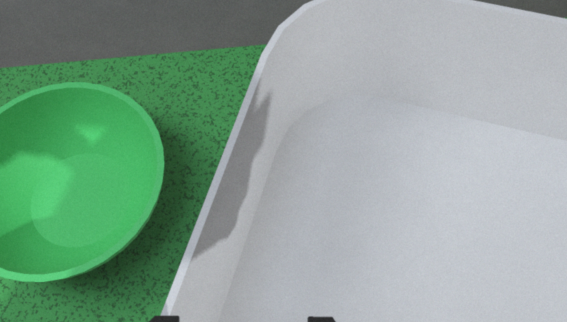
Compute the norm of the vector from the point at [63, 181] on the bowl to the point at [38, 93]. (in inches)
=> 1.7
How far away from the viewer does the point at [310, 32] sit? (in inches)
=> 8.9
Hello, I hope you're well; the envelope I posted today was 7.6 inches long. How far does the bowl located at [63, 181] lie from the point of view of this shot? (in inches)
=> 10.5
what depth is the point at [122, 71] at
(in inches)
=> 11.8
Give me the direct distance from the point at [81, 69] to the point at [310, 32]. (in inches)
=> 5.7
